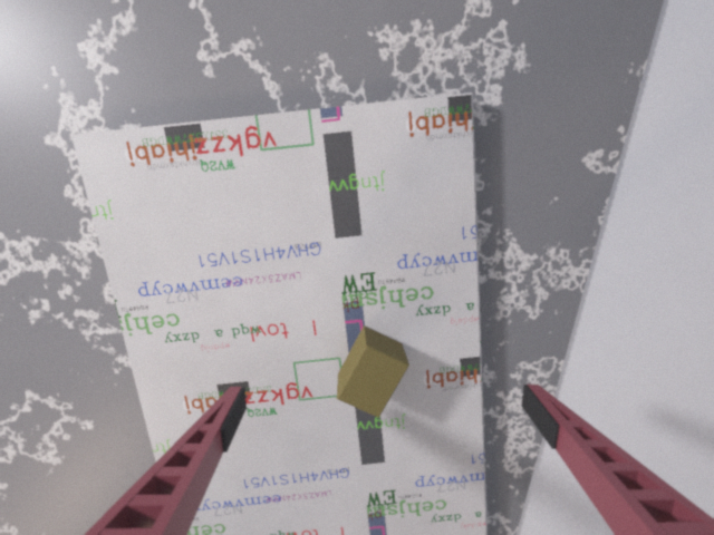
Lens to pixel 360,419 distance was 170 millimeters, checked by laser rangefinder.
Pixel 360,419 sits 170 millimeters from the camera.
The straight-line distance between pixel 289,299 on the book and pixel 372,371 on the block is 45 millimeters.
